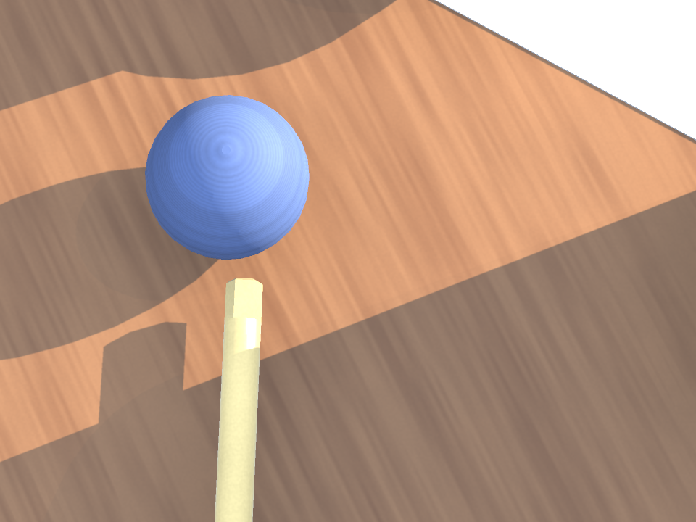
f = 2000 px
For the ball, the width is 3.9 cm.
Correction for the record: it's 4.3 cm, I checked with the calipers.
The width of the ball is 4.3 cm.
